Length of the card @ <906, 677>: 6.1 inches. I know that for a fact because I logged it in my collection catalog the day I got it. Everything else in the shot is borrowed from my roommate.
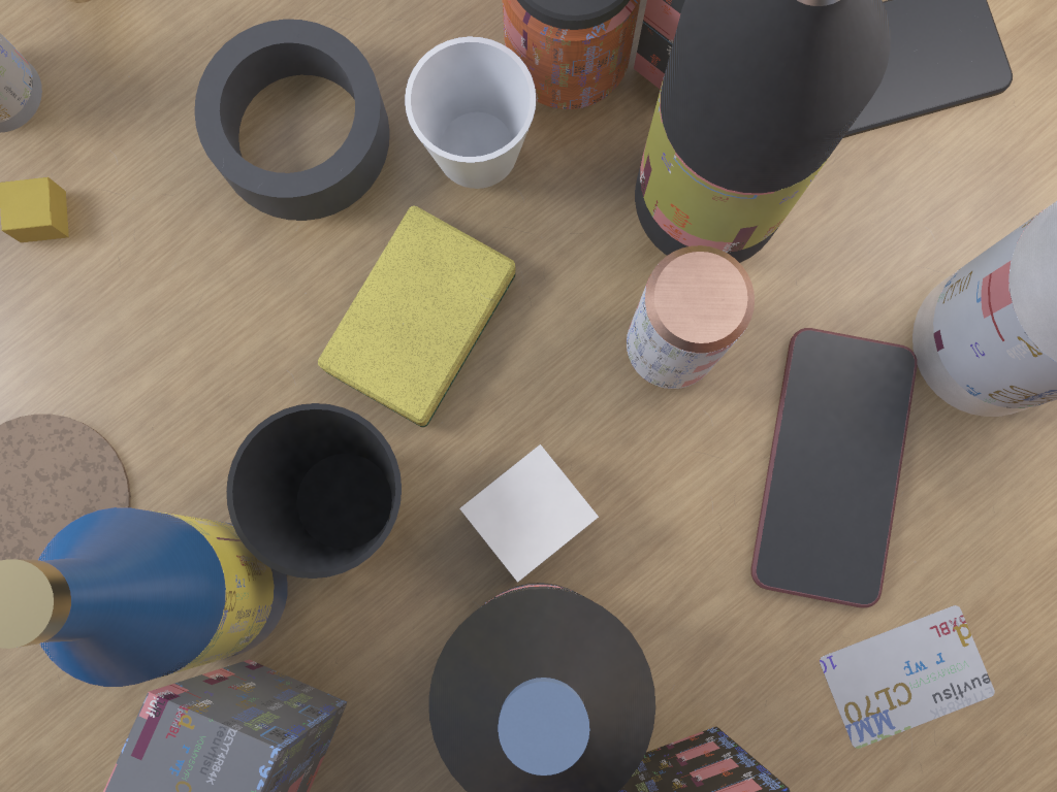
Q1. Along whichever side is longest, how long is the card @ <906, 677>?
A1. 6.1 inches

